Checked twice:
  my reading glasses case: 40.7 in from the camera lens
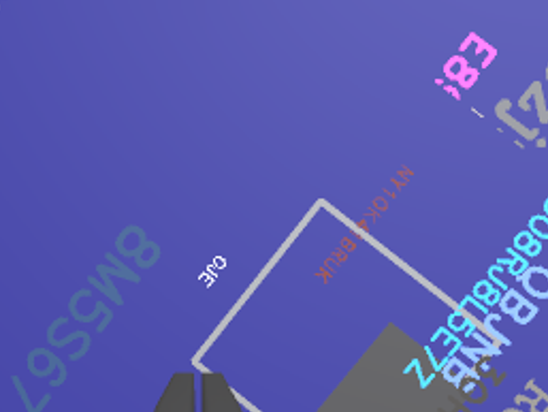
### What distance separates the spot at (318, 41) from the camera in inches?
Maybe 9.1 in.

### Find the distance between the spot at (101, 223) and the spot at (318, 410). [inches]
Around 3.1 in.

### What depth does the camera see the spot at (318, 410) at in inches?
Close to 9.1 in.

